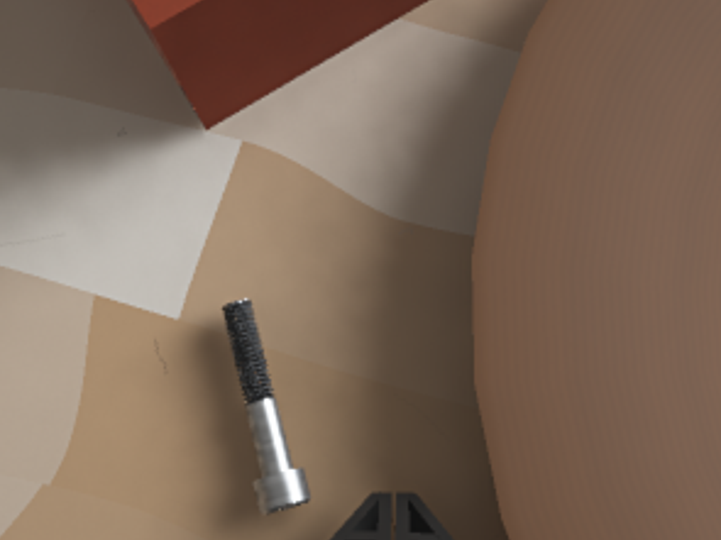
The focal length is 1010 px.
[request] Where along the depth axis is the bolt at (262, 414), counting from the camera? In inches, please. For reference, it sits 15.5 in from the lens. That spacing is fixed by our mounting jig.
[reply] 15.5 in.
